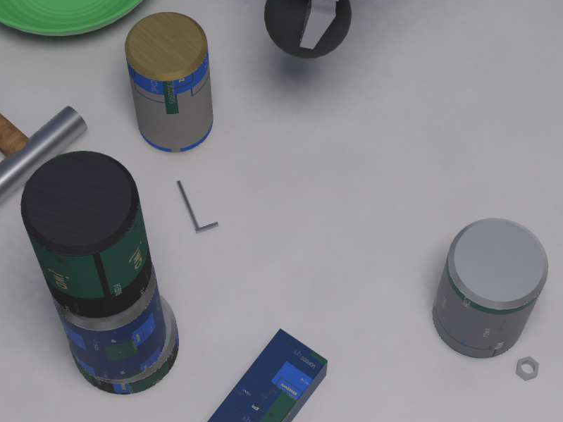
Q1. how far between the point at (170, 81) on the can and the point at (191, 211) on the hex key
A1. 0.127 meters

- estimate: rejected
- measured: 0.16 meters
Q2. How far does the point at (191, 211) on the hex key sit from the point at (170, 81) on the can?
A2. 0.16 meters

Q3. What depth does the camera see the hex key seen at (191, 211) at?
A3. 1.354 meters

